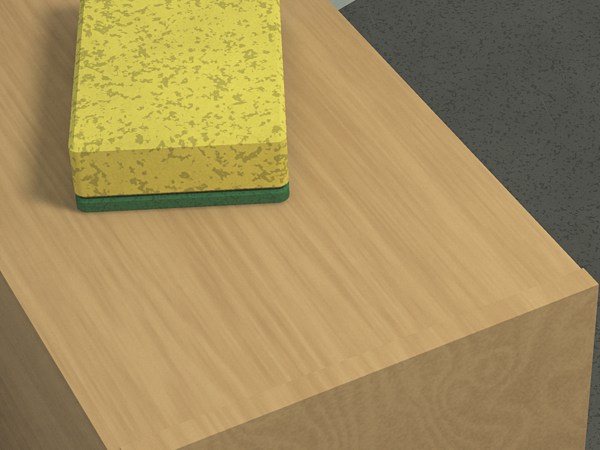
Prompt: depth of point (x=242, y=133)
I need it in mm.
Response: 671

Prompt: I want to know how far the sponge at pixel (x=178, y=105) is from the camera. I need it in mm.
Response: 684

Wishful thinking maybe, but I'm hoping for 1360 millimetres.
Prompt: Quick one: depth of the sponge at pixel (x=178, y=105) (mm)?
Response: 684

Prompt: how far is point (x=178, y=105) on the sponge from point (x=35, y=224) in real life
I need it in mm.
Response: 64

